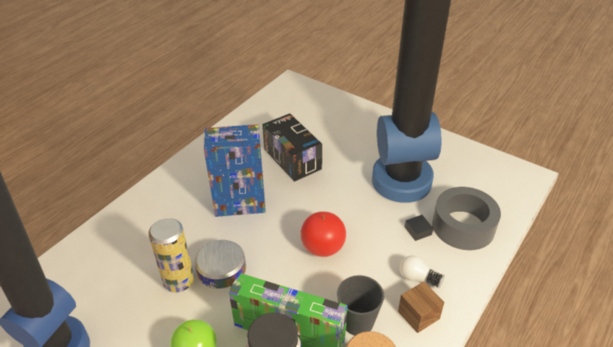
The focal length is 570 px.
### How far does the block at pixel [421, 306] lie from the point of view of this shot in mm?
877 mm

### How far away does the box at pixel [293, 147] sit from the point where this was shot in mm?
1124 mm

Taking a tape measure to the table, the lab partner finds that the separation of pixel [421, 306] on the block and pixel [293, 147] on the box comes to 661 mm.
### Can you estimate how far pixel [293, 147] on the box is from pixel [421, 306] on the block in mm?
661 mm

